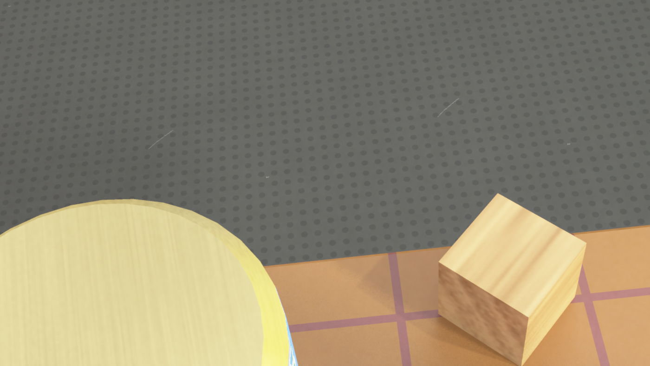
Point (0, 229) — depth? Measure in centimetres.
The scene depth at point (0, 229) is 113.9 centimeters.

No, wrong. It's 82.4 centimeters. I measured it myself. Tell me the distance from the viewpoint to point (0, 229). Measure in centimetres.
In camera coordinates, point (0, 229) has a depth of 82.4 centimeters.

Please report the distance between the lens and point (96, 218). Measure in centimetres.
Measured from the camera, point (96, 218) is 13.9 centimeters away.

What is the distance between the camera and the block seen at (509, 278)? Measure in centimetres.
The camera is separated from the block seen at (509, 278) by 19.4 centimeters.

